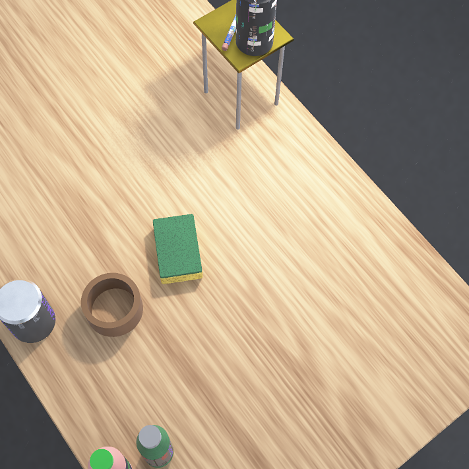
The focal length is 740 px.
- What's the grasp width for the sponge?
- About 7.1 centimeters.
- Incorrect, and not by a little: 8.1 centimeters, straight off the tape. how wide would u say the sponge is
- 8.1 centimeters wide.
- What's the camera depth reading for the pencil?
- 142.6 centimeters.
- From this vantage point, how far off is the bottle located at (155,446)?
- The camera is 116.9 centimeters from the bottle located at (155,446).
